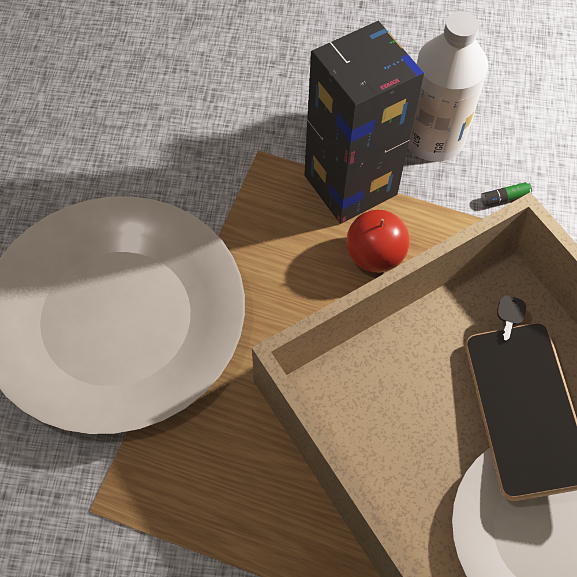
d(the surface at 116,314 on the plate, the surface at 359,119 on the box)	11.4 inches
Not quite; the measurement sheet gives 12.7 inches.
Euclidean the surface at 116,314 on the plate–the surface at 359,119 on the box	12.7 inches
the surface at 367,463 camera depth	33.7 inches
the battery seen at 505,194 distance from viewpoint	39.1 inches
